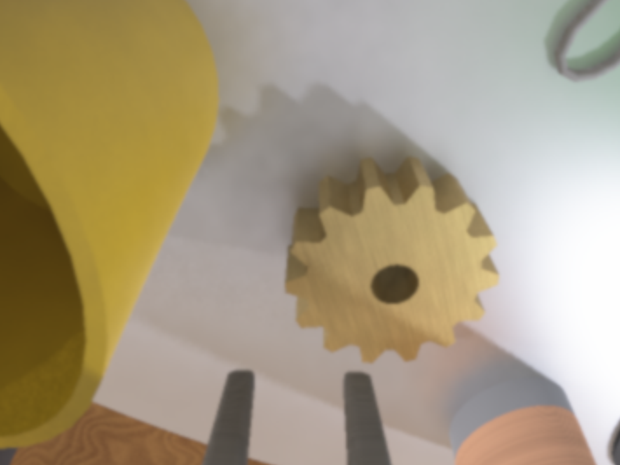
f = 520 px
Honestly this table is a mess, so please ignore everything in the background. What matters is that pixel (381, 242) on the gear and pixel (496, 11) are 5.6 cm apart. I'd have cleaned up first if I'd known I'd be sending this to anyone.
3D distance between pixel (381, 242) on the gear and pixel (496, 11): 5.6 cm
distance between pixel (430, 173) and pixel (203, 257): 6 cm
